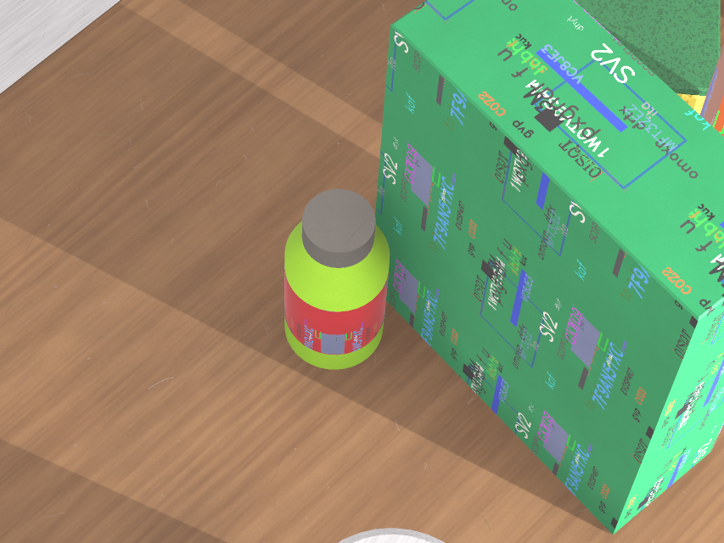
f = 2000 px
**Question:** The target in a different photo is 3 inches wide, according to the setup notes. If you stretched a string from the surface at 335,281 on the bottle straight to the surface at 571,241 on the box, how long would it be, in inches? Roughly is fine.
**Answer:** Approximately 5 inches.

